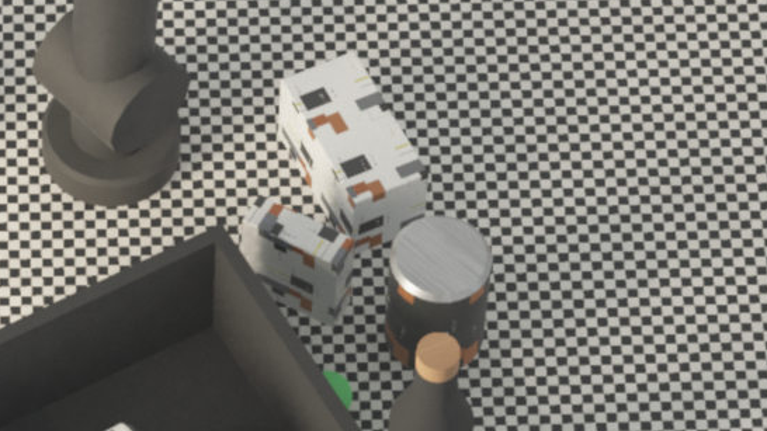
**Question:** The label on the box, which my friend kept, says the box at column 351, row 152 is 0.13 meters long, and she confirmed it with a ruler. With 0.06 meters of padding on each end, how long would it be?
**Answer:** 0.25 meters.

